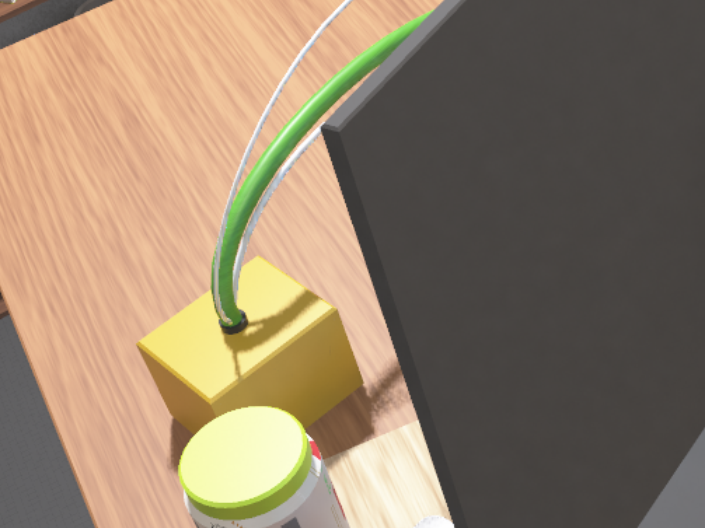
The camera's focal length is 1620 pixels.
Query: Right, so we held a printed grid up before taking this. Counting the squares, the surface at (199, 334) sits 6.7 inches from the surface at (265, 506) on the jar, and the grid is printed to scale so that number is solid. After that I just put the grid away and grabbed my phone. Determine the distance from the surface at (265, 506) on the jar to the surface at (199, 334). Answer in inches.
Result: Straight line: 6.7 inches.
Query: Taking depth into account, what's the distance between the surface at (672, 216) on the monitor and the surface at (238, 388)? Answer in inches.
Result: Straight line: 13.4 inches.
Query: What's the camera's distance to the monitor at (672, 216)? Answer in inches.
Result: 27.6 inches.
